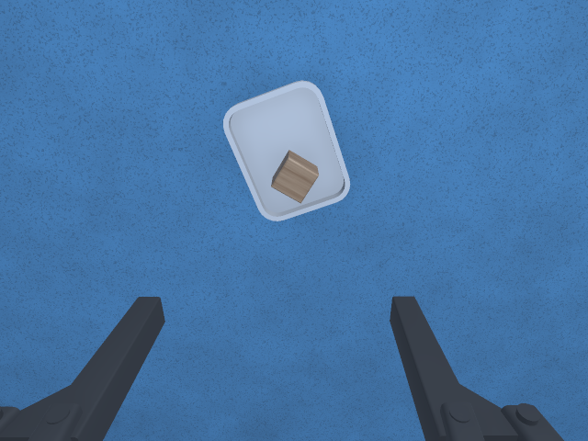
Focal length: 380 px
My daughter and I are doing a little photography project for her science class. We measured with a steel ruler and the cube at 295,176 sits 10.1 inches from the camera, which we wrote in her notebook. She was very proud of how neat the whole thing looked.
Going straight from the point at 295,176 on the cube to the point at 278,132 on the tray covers 1.4 inches.
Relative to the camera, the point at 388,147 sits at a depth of 10.8 inches.
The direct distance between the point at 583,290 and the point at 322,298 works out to 9.2 inches.
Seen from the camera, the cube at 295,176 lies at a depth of 10.1 inches.
